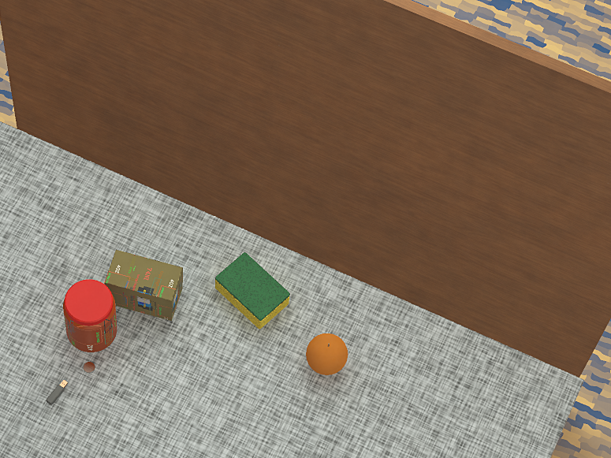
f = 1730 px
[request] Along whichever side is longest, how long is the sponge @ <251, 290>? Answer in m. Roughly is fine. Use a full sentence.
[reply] The true length of the sponge @ <251, 290>, not its pixel size, is 0.1 m.
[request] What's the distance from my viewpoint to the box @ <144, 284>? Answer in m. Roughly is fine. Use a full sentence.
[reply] The distance from the camera to the box @ <144, 284> is 2.8 m.
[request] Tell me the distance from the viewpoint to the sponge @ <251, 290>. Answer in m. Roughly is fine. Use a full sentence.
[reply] The depth of the sponge @ <251, 290> is 2.9 m.
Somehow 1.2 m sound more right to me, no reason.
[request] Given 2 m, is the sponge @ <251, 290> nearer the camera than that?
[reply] no
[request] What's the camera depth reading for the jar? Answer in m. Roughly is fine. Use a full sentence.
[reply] The distance from the camera to the jar is 2.8 m.
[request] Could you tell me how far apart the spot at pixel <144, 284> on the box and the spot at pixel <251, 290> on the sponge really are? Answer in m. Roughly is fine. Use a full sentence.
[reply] Taking depth into account, the spot at pixel <144, 284> on the box and the spot at pixel <251, 290> on the sponge are 0.2 m apart.
